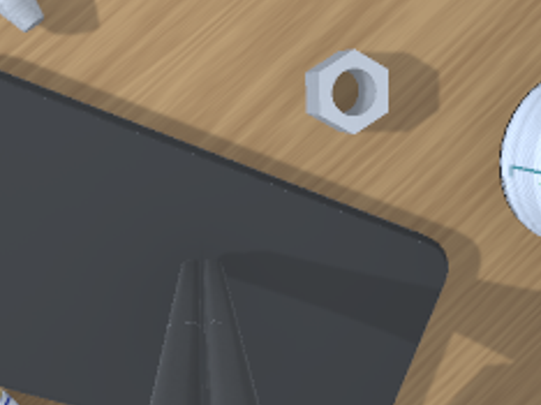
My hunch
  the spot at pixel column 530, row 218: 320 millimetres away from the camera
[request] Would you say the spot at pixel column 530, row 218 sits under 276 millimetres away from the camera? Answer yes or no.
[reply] yes
